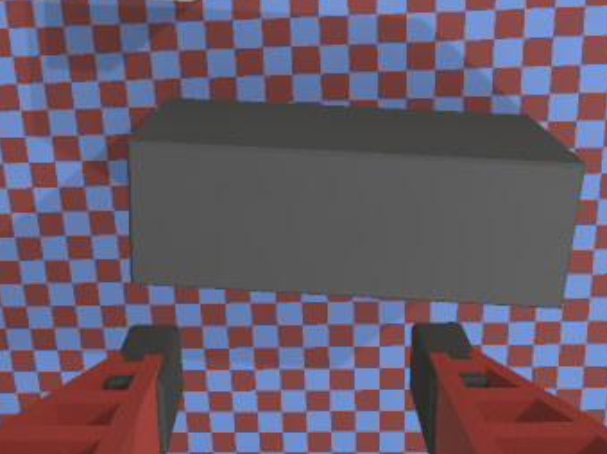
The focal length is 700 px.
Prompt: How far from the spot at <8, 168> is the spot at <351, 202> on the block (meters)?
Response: 0.133m

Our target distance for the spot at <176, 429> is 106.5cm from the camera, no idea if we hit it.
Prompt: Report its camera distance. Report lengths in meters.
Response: 0.29m

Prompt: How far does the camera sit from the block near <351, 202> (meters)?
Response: 0.19m

